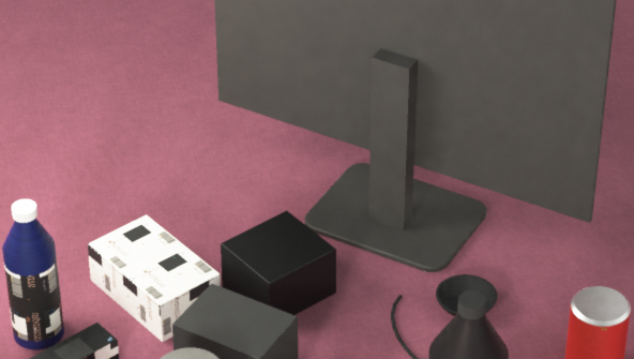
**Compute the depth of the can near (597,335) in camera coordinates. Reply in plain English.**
About 7.6 feet.

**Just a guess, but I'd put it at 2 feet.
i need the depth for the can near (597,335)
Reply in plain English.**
7.6 feet or so.

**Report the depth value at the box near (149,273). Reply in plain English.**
It's 8 feet away.

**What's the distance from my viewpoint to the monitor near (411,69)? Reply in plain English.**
Depth: 8 feet.

